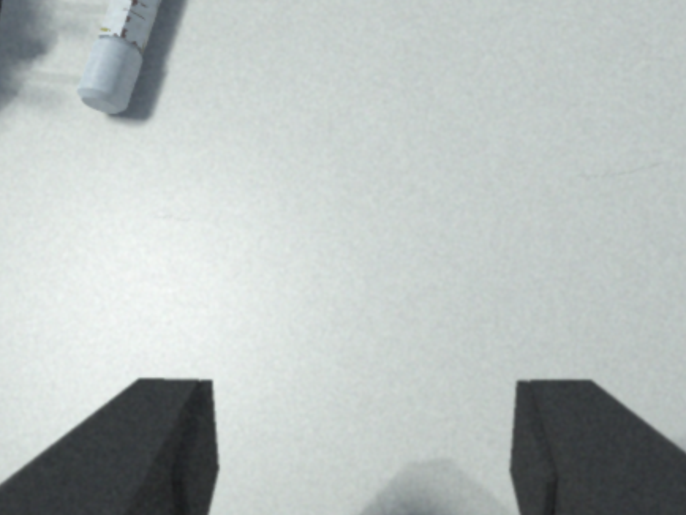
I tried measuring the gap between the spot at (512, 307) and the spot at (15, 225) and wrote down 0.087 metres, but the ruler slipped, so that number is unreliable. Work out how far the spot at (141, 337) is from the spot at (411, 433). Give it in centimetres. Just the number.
4.1

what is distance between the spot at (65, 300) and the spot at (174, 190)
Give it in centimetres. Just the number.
2.2

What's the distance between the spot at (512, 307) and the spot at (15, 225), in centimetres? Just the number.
7.6

